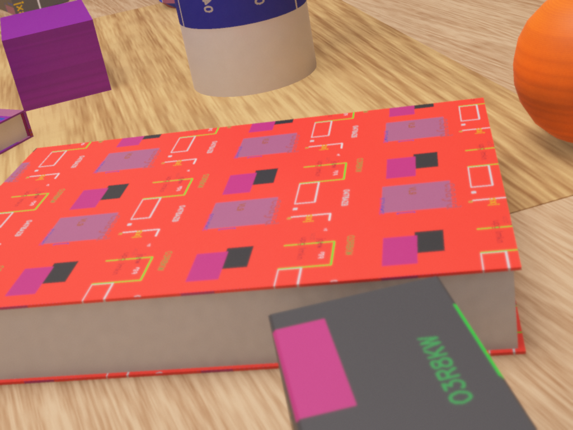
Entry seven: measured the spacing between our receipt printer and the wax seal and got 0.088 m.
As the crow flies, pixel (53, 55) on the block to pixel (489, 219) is 0.353 m.
